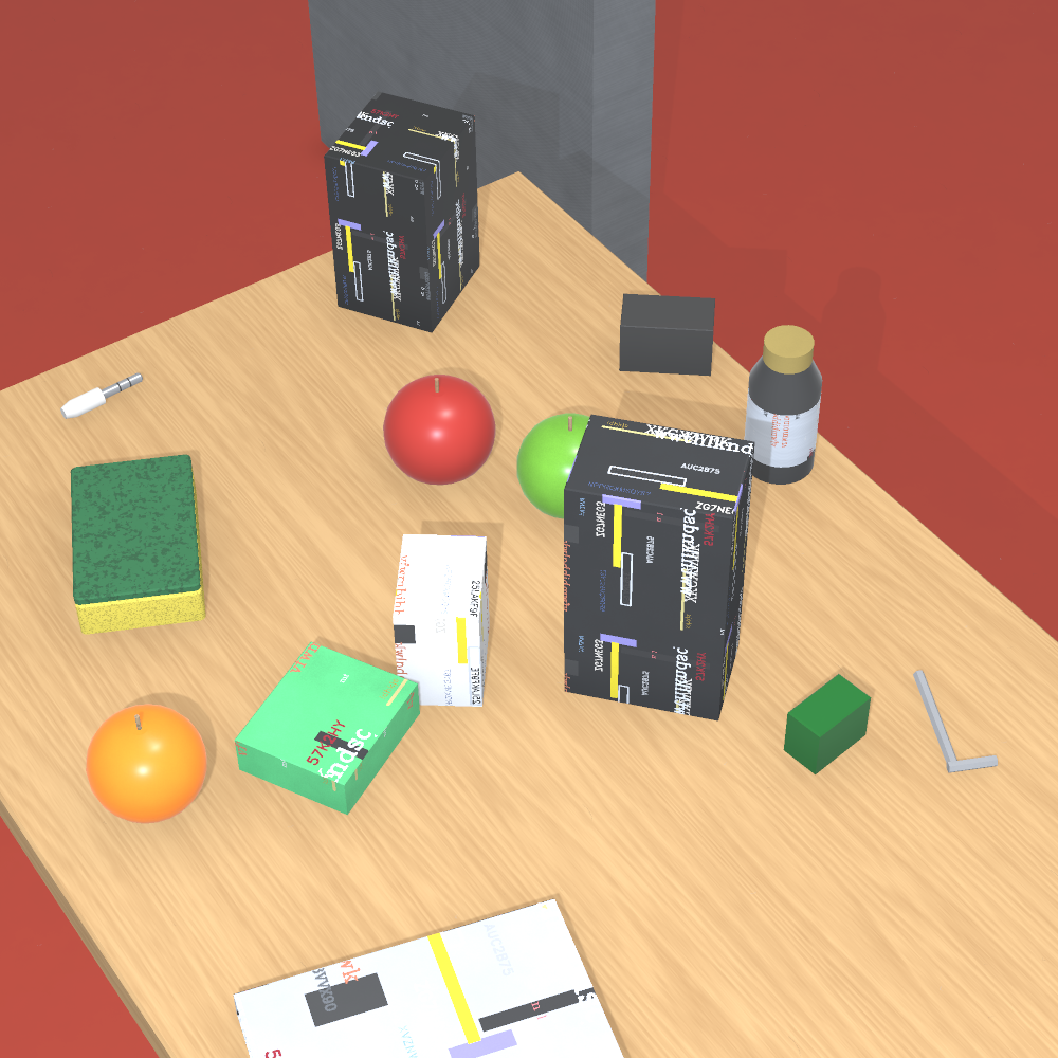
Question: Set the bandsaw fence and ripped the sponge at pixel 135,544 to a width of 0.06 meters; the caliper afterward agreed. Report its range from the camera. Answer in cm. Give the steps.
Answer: Actual span ≈ 6.0 cm (given)
Opposite edges: (71, 549), (199, 539)
Span in the image = sqrt((199 - 71)^2 + (549 - 539)^2) = 128 px
Focal length ≈ 2290 px
Depth = focal length * actual span / span in the image = 2290 * 6.0 / 128 = 107.3 cm
